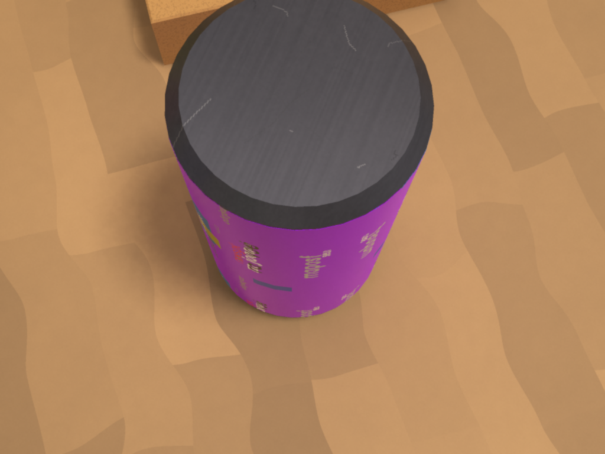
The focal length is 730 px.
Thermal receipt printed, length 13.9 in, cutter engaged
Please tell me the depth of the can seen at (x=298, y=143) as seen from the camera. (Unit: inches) 6.7
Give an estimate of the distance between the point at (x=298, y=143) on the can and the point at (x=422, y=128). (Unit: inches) 1.2
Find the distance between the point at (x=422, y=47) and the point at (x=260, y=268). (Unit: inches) 6.1
